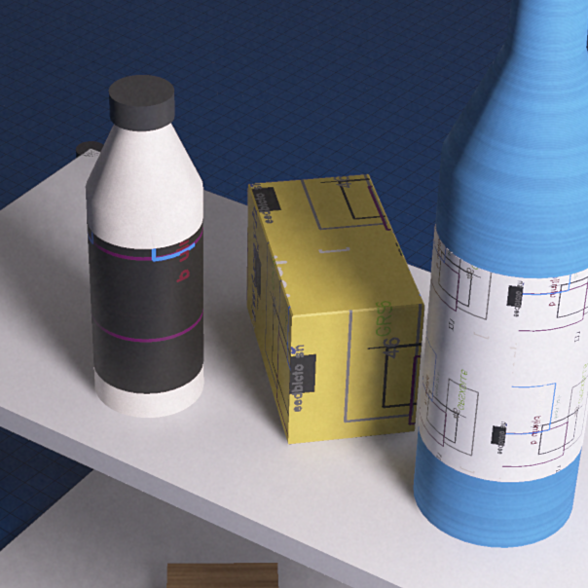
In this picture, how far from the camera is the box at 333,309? 879 millimeters
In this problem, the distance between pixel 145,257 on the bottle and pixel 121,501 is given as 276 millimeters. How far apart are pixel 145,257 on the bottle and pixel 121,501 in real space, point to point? 276 millimeters
